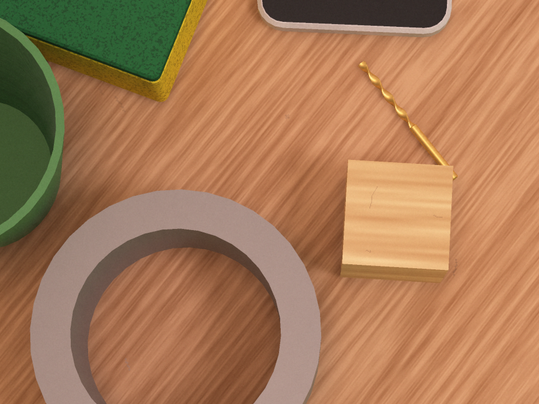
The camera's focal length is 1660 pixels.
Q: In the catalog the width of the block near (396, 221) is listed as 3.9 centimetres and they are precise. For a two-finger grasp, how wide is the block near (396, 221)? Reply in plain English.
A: The span of the block near (396, 221) from edge to edge is 3.9 centimetres.
